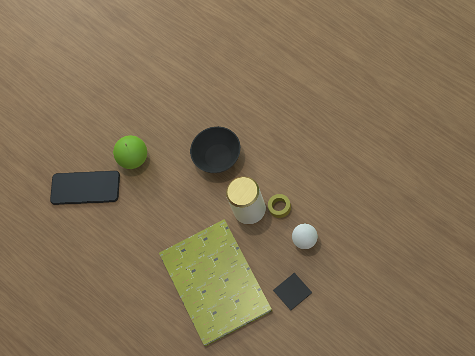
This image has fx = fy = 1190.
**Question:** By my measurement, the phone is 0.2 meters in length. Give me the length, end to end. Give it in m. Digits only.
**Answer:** 0.2

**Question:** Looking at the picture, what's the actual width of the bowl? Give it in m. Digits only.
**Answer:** 0.14

